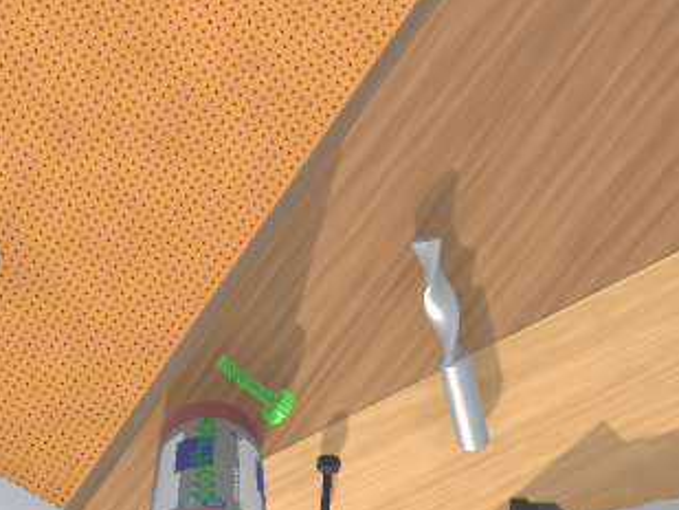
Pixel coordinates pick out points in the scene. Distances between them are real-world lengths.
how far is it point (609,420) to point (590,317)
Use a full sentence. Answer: The direct distance between point (609,420) and point (590,317) works out to 48 millimeters.
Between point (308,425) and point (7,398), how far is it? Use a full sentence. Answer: Measured in 3D, the distance from point (7,398) to point (308,425) is 941 millimeters.
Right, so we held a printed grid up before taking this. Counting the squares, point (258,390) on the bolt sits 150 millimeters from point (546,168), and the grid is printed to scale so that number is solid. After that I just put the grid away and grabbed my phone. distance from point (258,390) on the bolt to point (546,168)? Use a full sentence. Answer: In the real scene, point (258,390) on the bolt and point (546,168) are separated by 150 millimeters, point to point.
